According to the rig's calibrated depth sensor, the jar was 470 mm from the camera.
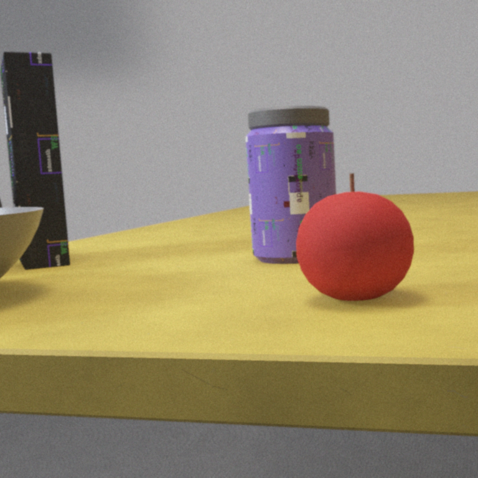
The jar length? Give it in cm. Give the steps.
Depth ≈ 47.0 cm, as given
Edge pixels: (288, 106), (295, 263)
Size in pixels = √((295 − 288)² + (263 − 106)²) = 157 px
Focal length ≈ 650 px
Actual size = depth × size in pixels ÷ focal length = 47.0 × 157 ÷ 650 = 11.4 cm
